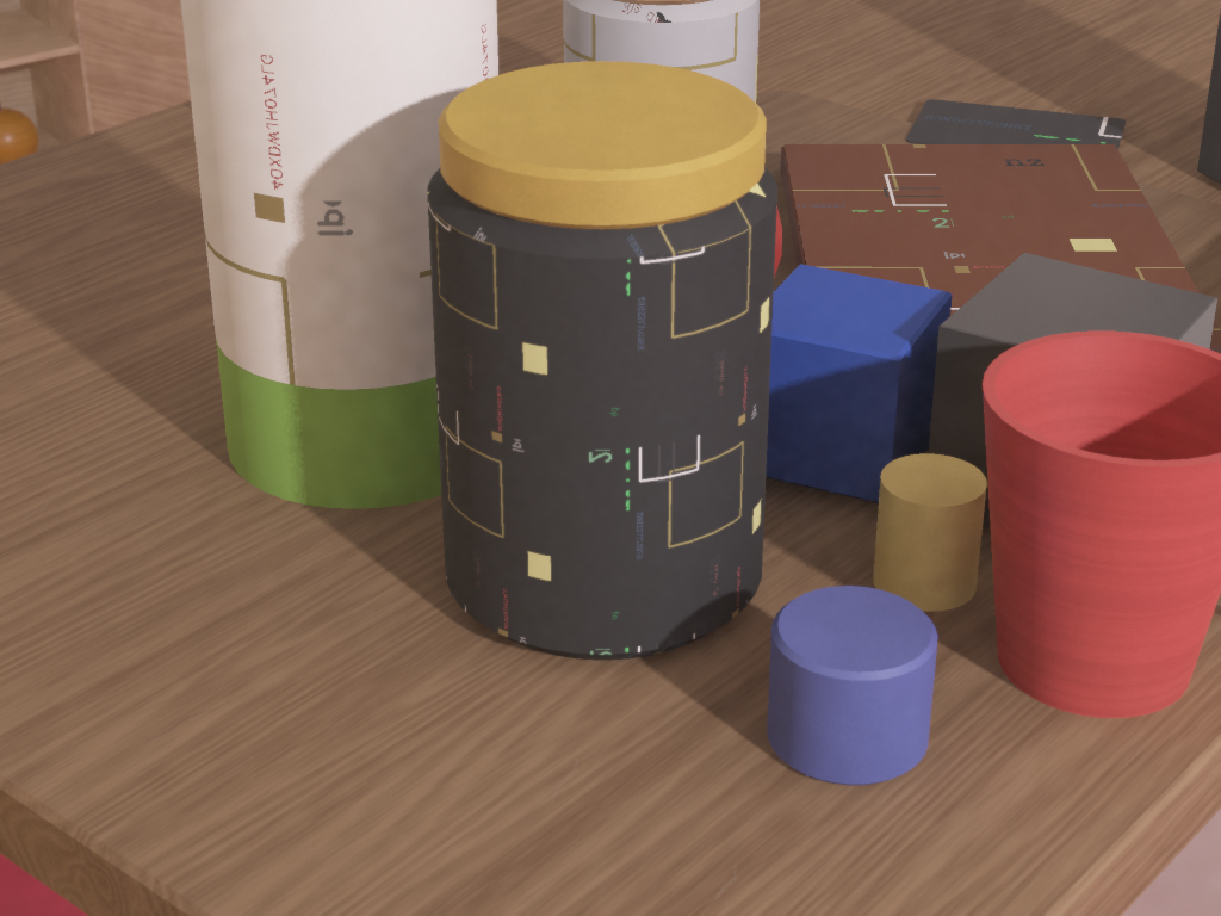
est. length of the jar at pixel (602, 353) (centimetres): 16
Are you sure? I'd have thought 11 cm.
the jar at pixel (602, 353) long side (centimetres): 16
